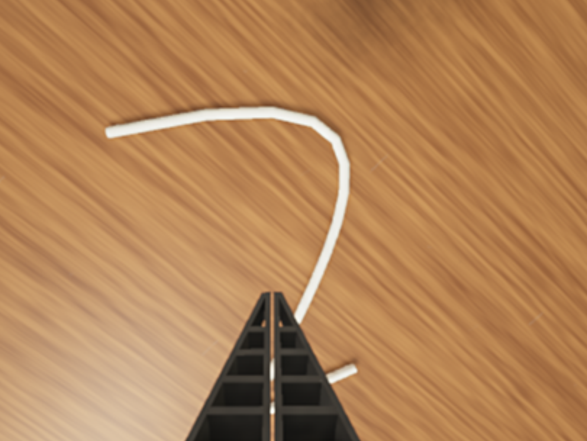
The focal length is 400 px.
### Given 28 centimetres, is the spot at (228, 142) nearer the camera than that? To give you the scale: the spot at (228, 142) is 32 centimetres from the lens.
no

